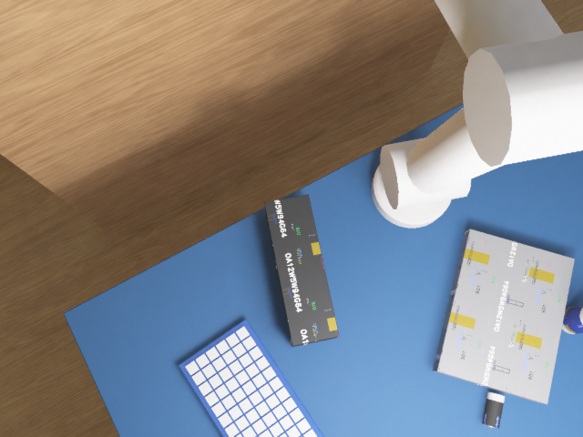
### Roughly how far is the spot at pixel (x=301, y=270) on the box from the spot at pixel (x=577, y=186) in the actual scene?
51.4 cm

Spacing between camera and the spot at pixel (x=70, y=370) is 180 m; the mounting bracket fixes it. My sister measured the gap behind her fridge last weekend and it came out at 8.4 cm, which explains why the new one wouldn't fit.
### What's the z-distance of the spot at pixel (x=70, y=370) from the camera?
That 180 m doesn't fit this picture. I'd estimate 176.2 cm.

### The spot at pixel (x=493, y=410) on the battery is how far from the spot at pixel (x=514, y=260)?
23.8 cm

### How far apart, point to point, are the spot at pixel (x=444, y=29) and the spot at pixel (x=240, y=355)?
121.3 cm

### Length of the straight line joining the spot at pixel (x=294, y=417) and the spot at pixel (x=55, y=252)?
119 cm

